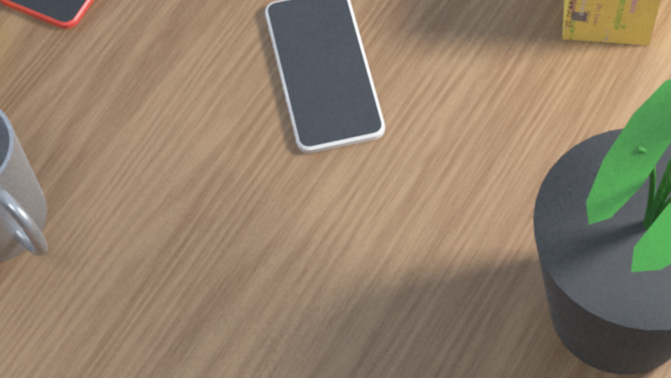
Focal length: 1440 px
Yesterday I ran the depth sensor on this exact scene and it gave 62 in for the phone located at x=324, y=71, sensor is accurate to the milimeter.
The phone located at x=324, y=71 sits 62 in from the camera.
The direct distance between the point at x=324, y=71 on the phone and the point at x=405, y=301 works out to 11 in.
